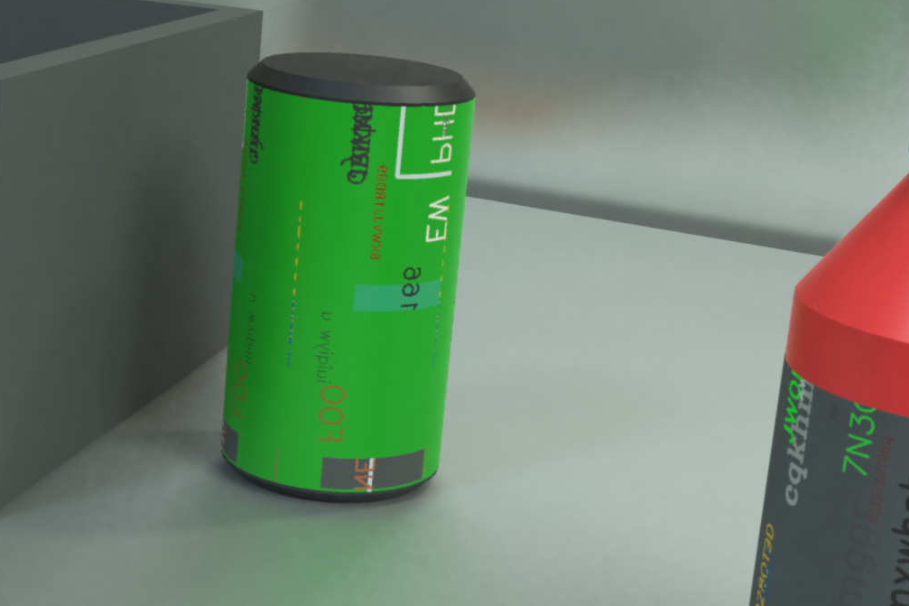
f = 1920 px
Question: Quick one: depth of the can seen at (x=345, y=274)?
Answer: 53.5 cm

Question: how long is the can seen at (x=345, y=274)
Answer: 13.1 cm

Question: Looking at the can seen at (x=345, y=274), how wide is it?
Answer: 6.4 cm

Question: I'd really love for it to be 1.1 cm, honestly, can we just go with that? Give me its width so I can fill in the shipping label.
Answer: 6.4 cm

